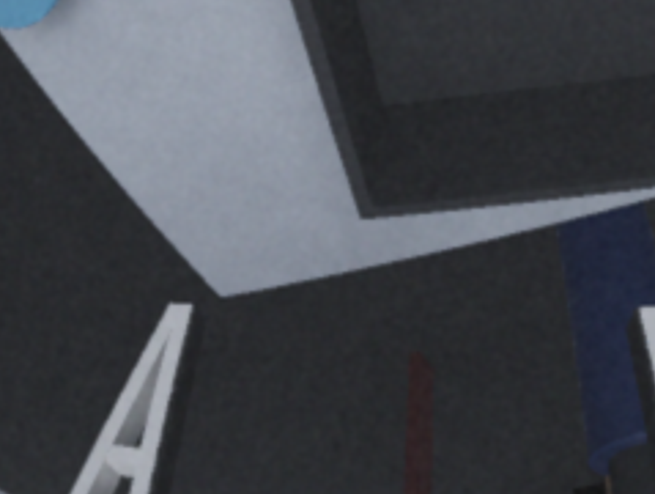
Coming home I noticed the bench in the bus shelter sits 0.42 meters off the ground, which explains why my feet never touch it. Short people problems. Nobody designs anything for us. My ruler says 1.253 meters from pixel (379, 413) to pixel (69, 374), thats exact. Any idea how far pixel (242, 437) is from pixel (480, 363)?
The distance from pixel (242, 437) to pixel (480, 363) is 1.183 meters.
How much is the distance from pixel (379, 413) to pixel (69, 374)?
Straight-line distance, pixel (379, 413) to pixel (69, 374): 1.253 meters.
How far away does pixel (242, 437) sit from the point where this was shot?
The depth of pixel (242, 437) is 2.767 meters.
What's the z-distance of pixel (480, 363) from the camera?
Pixel (480, 363) sits 2.086 meters from the camera.
